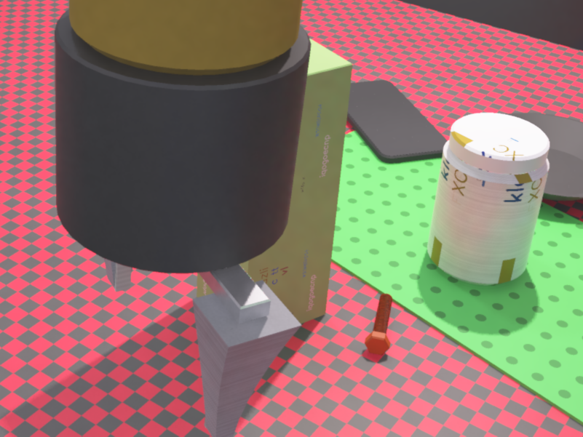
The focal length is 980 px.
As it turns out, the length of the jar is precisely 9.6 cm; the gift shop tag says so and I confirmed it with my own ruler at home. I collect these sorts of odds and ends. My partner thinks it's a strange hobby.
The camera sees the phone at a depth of 70.7 cm.
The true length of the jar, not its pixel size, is 9.6 cm.
